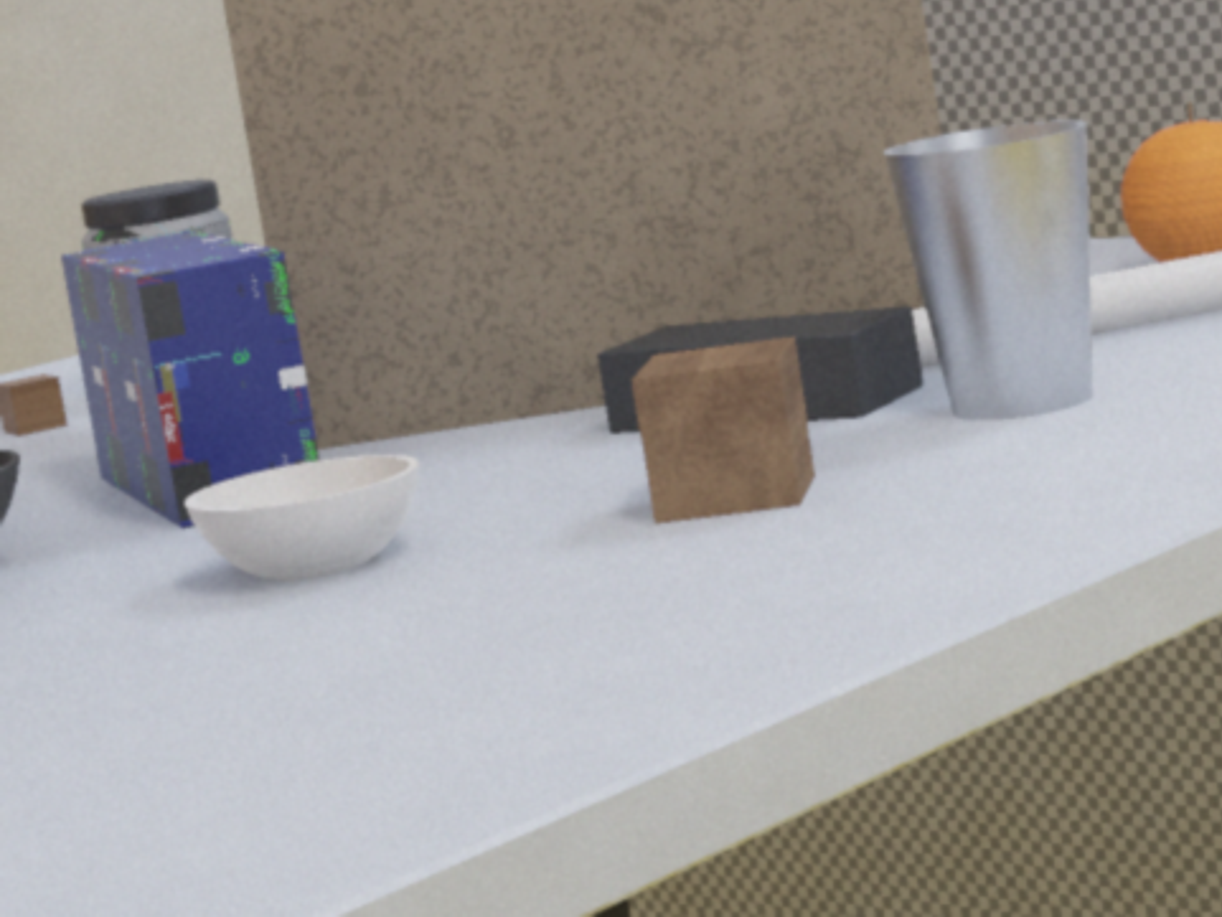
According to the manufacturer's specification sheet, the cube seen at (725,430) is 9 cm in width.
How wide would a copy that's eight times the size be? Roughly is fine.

That would be 72 cm.

